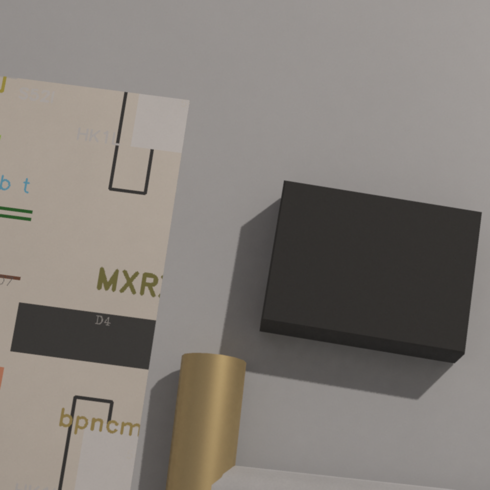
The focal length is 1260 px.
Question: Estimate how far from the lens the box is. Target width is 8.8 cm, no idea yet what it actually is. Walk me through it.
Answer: True size ≈ 8.4 cm
Edges: (271, 255), (472, 288)
Size in pixels = √((472 - 271)² + (288 - 255)²) = 204 px
Depth = focal length × true size / size in pixels = 1260 × 8.4 / 204 = 51.9 cm
